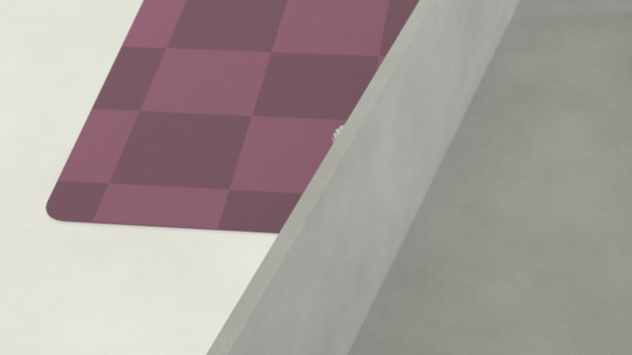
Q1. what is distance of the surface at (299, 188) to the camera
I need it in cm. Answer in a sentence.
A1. The z-distance from the camera to the surface at (299, 188) is 43.1 centimetres.

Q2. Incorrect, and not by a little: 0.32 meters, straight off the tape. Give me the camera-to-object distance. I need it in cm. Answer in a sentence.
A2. The z-distance from the camera to the surface at (299, 188) is 32 centimetres.

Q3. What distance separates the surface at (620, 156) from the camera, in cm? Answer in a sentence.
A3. The camera depth at the surface at (620, 156) is 32 centimetres.

